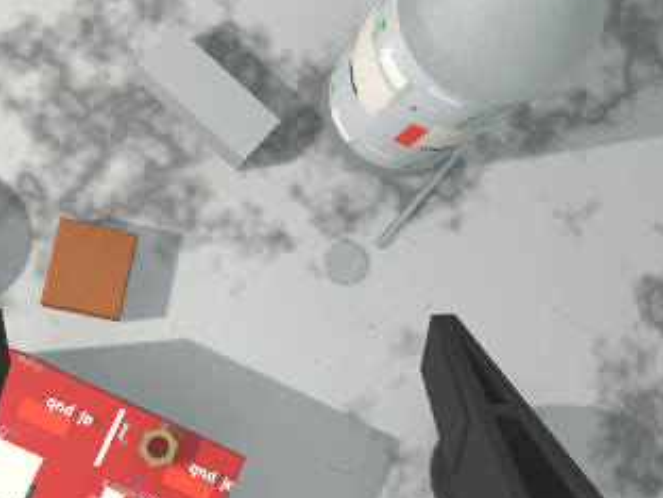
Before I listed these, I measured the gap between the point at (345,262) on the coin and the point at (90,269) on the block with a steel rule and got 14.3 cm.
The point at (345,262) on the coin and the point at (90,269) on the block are 14.3 cm apart.
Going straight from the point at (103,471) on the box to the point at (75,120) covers 19.7 cm.
